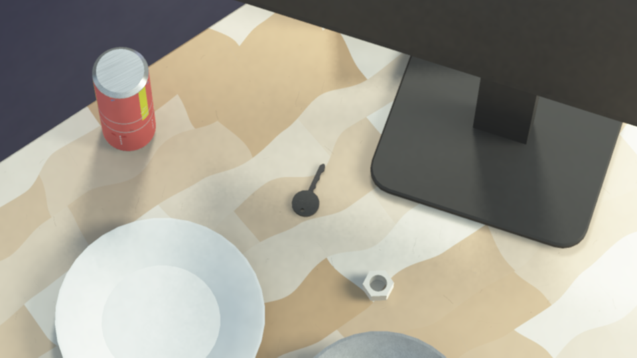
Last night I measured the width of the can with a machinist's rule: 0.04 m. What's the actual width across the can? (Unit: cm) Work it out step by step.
Physical span ≈ 4.0 cm (as stated)
There's nothing to calculate: the width is 4.0 cm.
